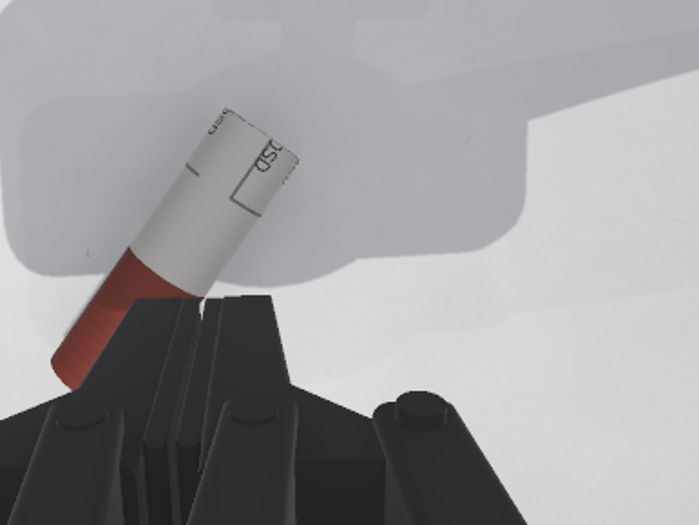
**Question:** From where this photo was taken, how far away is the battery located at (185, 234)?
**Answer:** about 0.162 metres

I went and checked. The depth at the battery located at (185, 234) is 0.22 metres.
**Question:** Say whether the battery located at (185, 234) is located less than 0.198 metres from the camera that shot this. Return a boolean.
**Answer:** false

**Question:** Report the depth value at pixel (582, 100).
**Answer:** about 0.264 metres

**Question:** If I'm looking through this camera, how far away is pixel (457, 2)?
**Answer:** about 0.249 metres

